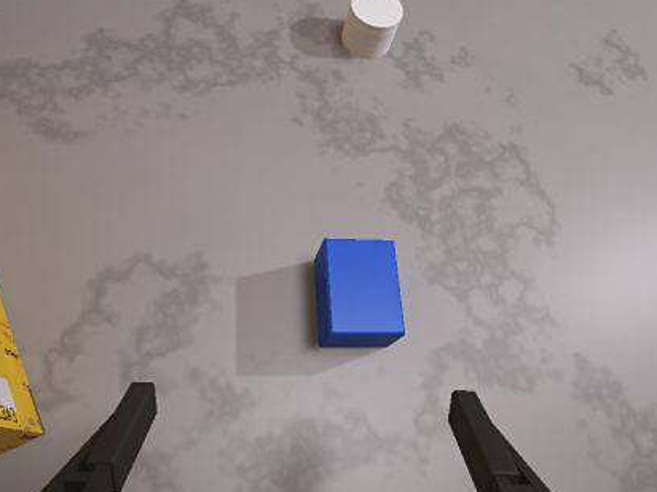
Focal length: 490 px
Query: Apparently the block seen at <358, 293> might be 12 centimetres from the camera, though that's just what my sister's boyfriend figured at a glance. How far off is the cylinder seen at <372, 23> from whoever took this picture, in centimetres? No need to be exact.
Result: ~31 centimetres
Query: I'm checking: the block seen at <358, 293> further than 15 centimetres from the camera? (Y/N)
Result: Y
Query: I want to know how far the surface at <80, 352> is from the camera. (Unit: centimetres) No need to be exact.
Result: ~22 centimetres
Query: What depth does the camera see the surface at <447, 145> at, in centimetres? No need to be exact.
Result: ~31 centimetres
